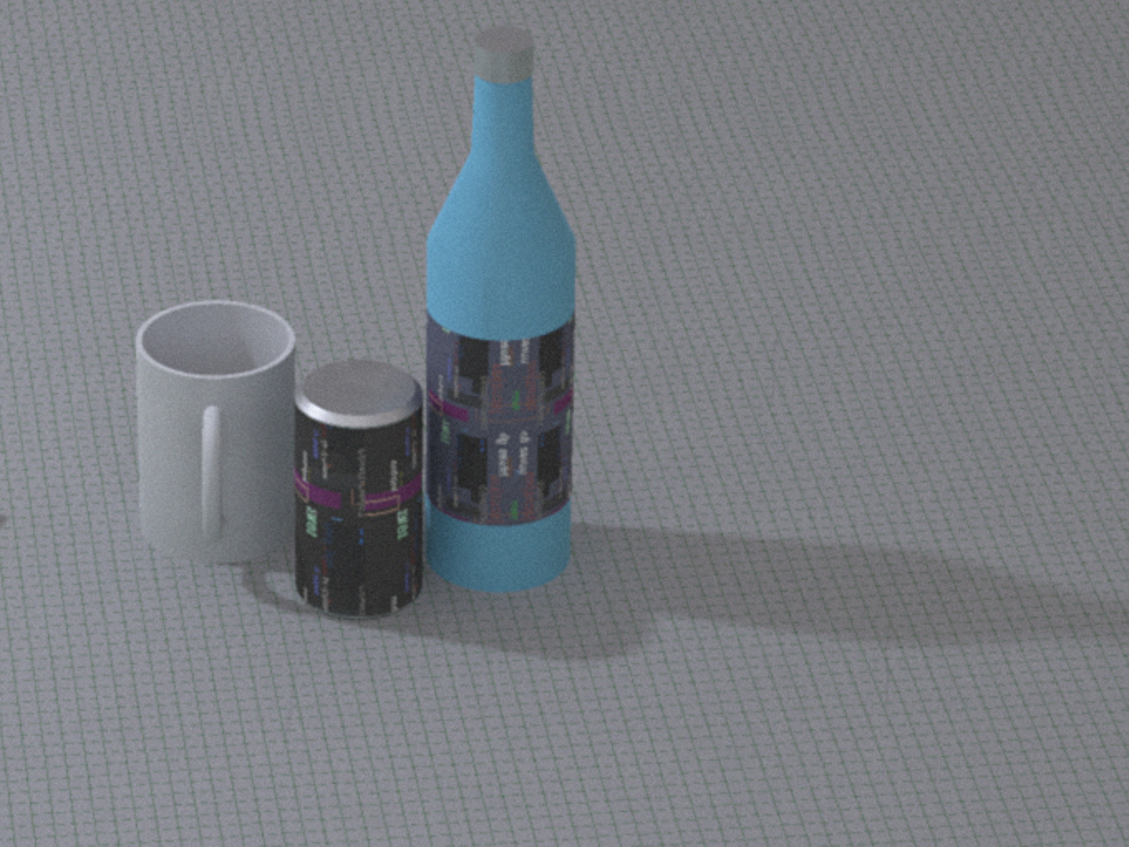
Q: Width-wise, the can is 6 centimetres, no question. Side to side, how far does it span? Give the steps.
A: Real span ≈ 6.0 cm (your figure)
No estimate is needed, so the answer is 6.0 cm.
